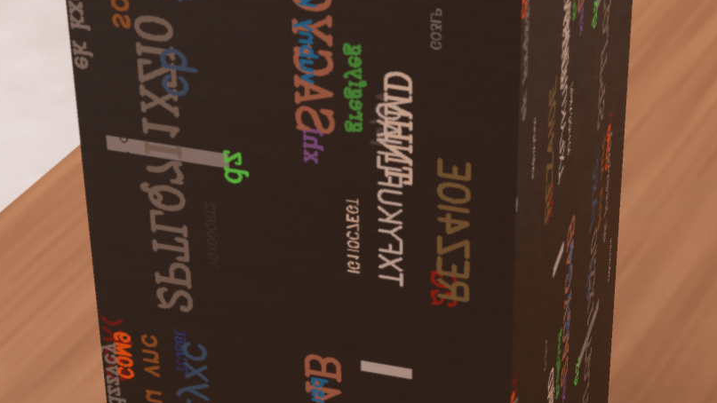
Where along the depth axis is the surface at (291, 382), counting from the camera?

346 mm

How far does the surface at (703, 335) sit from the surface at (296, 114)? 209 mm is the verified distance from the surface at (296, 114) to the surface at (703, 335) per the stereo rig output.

209 mm

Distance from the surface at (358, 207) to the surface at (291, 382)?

37 mm

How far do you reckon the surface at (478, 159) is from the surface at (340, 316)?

38 mm

